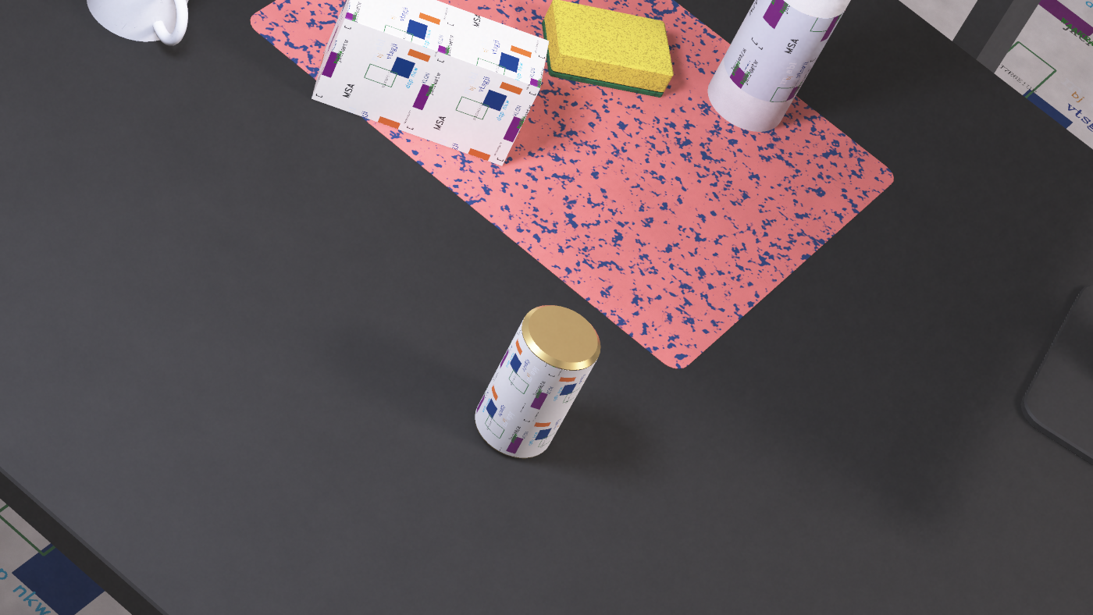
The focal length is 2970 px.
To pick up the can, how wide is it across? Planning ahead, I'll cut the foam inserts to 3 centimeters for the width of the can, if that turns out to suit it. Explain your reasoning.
Depth ≈ 234.9 cm
Opposite edges: (501, 361), (573, 401)
Apparent size = √((573 − 501)² + (401 − 361)²) = 82 px
Real size = depth × apparent size ÷ focal length = 234.9 × 82 ÷ 2970 = 6.5 cm
